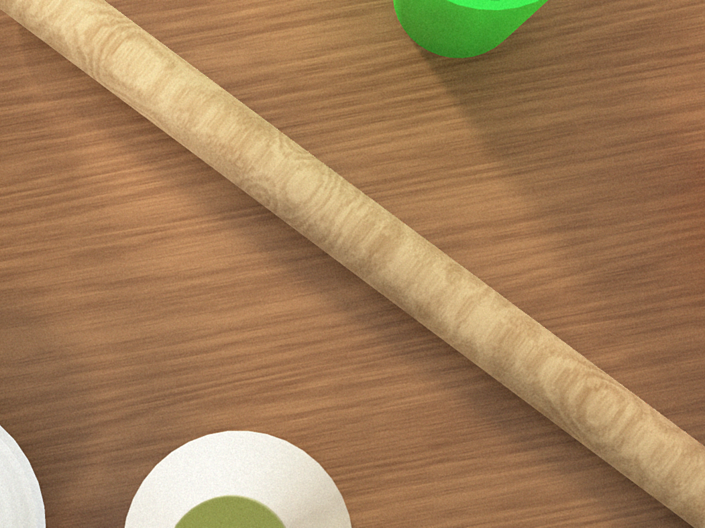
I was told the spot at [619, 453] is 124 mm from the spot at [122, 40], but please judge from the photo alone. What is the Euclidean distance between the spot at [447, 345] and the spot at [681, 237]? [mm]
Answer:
It's about 94 mm.
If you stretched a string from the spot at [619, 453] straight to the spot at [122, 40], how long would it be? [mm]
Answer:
About 224 mm.
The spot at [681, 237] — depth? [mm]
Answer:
Somewhere near 583 mm.
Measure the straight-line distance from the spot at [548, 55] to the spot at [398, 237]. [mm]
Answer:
My estimate is 94 mm.
